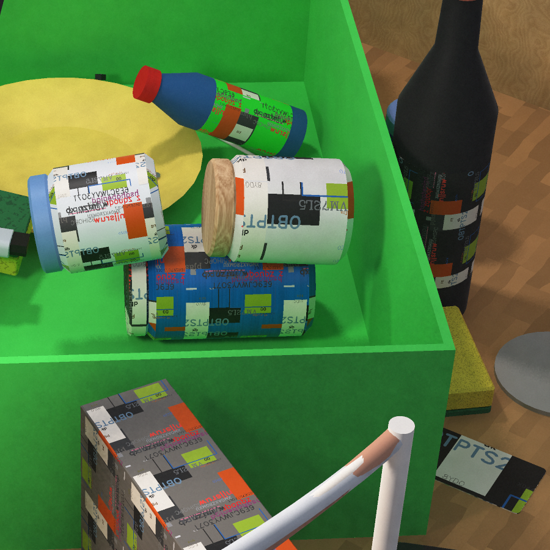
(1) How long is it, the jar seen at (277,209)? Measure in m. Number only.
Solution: 0.12
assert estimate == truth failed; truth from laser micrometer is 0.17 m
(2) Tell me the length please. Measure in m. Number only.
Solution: 0.17
